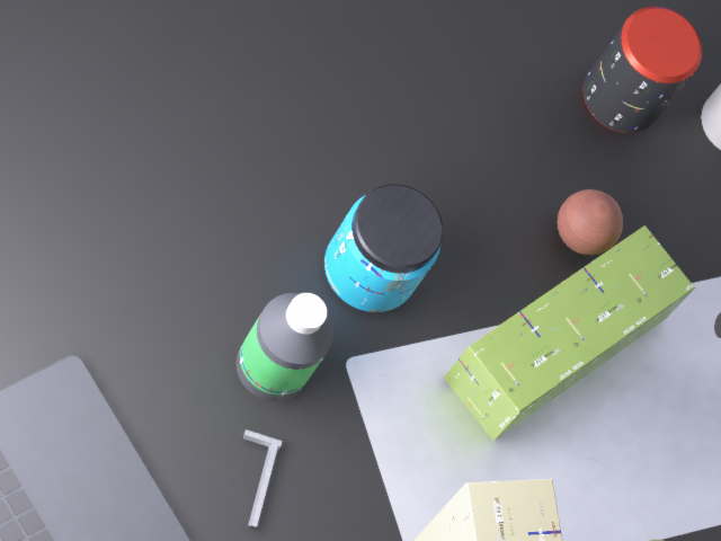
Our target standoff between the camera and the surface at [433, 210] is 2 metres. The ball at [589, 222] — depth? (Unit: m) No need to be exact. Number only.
2.5

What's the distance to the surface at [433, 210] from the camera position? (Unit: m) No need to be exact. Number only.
2.4

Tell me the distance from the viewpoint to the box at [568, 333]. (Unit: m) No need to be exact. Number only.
2.4

